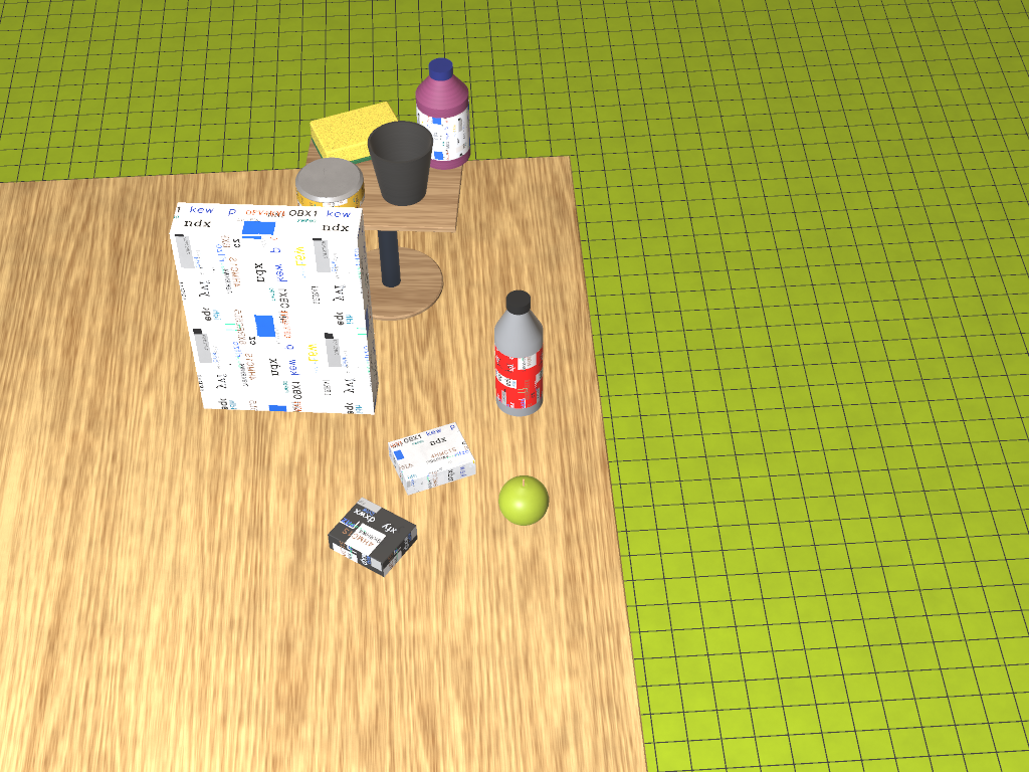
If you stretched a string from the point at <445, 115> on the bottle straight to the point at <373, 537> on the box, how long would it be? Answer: 0.54 metres
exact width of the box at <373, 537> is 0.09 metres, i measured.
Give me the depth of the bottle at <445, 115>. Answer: 2.39 metres
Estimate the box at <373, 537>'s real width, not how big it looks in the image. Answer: 0.09 metres
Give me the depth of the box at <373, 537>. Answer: 2.26 metres
